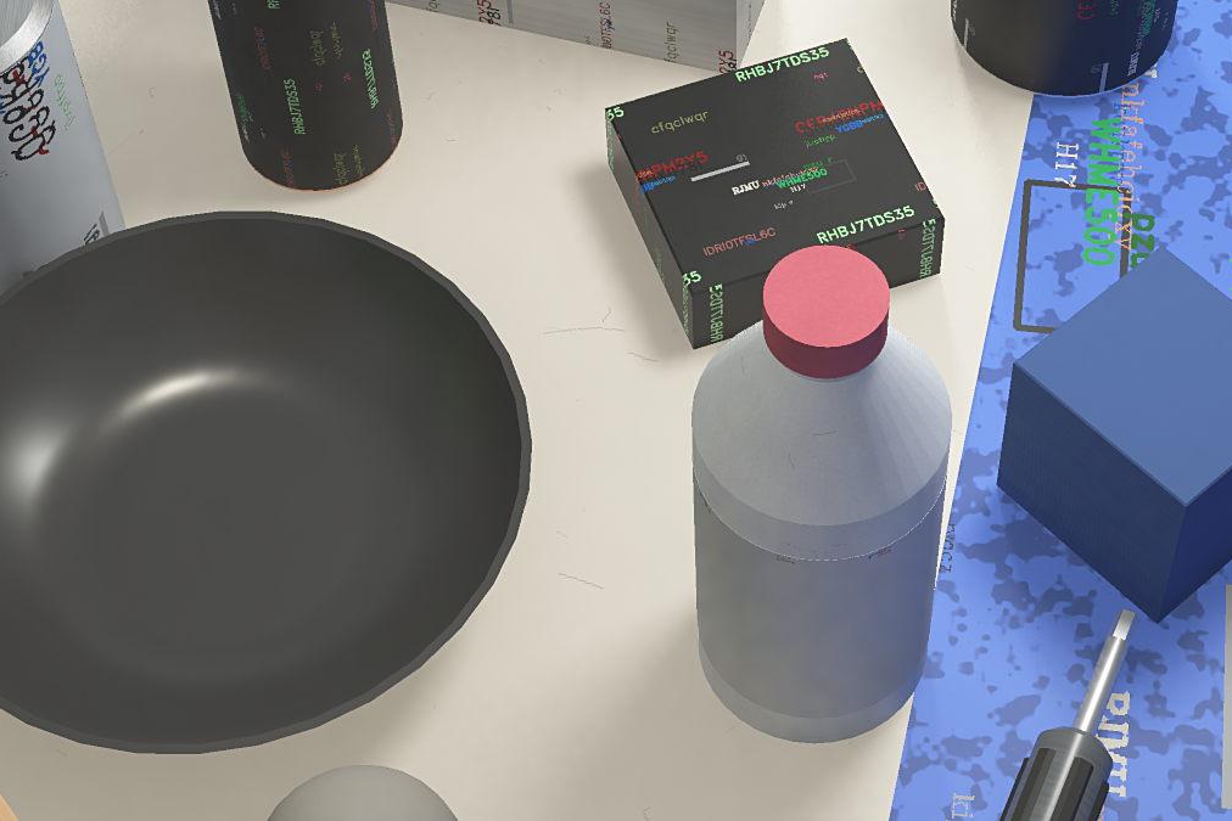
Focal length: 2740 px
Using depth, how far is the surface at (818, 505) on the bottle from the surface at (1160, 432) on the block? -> It comes to 126 mm.
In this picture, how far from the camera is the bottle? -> 668 mm, roughly.
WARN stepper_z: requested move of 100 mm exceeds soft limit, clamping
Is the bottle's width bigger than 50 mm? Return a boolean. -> true
